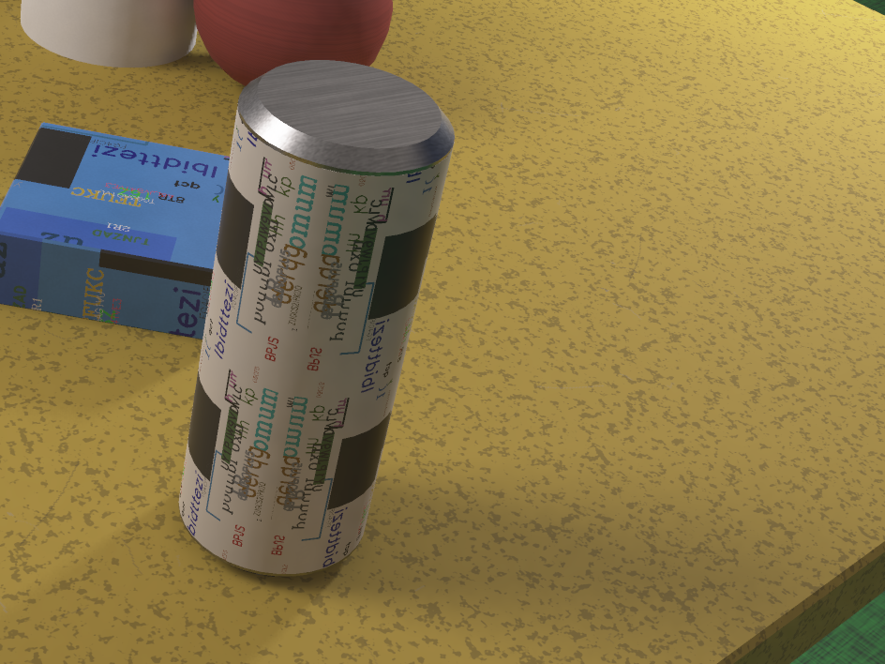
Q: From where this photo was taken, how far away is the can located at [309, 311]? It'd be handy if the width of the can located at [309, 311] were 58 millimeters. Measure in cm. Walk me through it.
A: Real size: about 5.1 cm
Edge pixels: (209, 296), (406, 342)
Size in the image = sqrt((406 - 209)^2 + (342 - 296)^2) = 202 px
Focal length: about 1630 px
Depth = focal length * real size / size in the image = 1630 * 5.1 / 202 = 41.2 cm
